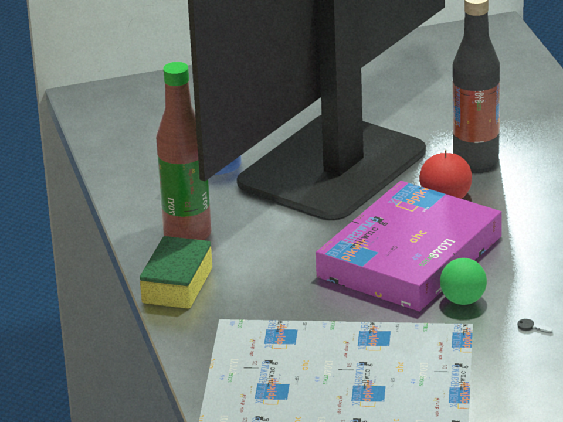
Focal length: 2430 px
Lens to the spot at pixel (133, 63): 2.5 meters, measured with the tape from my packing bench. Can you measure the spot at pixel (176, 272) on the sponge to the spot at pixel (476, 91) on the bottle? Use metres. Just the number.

0.35

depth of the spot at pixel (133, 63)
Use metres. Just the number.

2.5

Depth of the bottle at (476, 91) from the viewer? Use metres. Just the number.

2.27

